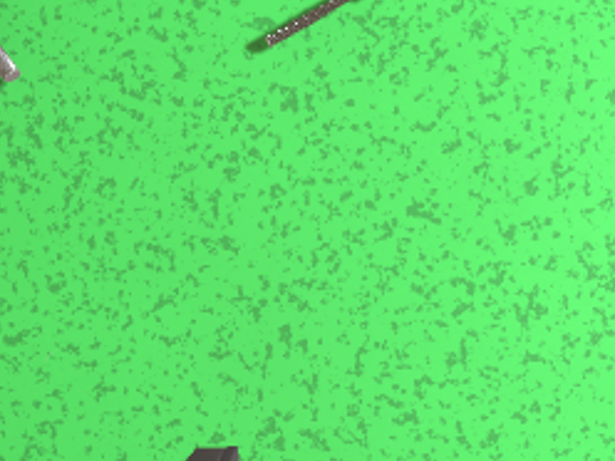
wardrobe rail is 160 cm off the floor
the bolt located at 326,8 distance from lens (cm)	22
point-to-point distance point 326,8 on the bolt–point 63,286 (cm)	8.4
